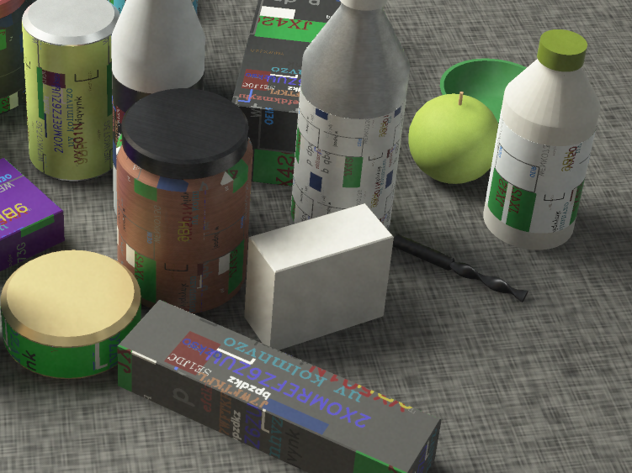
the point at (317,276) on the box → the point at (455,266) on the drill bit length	5 inches
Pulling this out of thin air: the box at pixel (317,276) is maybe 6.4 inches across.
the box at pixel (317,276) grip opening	3.7 inches
